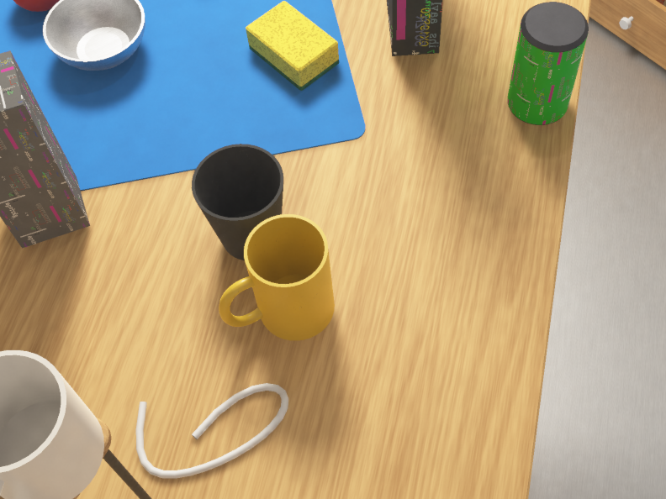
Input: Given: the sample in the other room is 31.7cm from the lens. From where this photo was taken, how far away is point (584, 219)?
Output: around 187.3cm
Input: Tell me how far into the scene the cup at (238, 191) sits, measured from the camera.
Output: around 91.3cm
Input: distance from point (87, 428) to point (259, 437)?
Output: around 30.3cm
